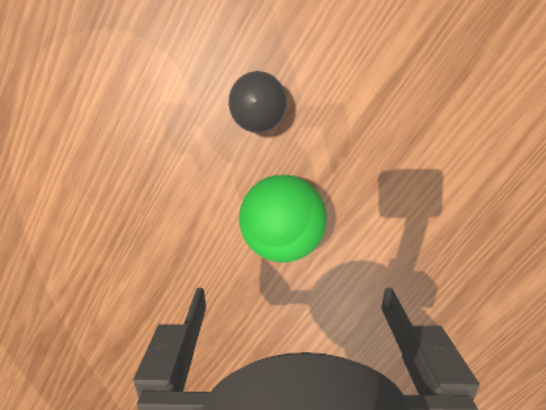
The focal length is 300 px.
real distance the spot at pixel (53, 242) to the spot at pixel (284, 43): 27.8 centimeters
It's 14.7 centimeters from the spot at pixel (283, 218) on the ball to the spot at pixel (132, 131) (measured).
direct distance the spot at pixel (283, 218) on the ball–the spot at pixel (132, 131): 14.7 centimeters
